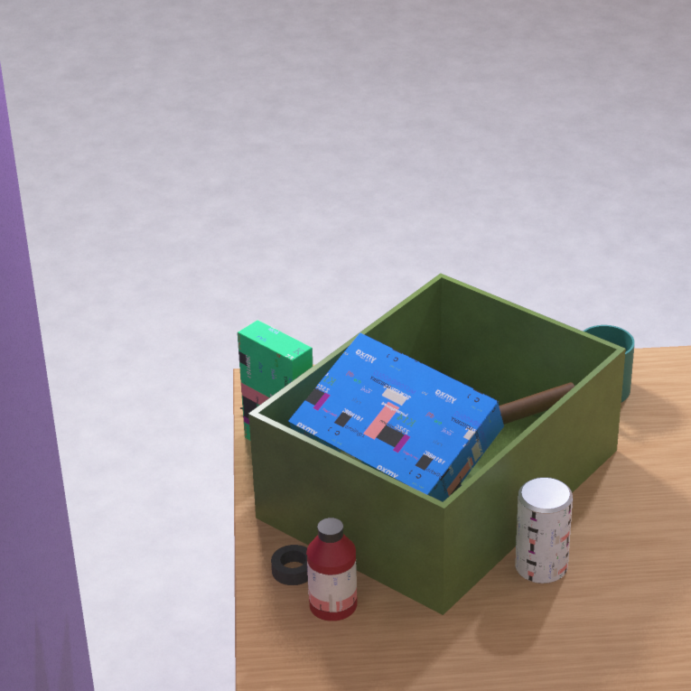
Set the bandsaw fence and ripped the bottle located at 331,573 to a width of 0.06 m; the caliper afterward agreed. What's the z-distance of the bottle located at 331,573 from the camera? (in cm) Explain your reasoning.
Actual size = 6.0 cm, as given
Opposite edges: (307, 569), (356, 569)
Apparent size = 356 - 307 = 49 px
Focal length ≈ 1800 px
Depth = focal length · actual size / apparent size = 1800 · 6.0 / 49 = 220.4 cm
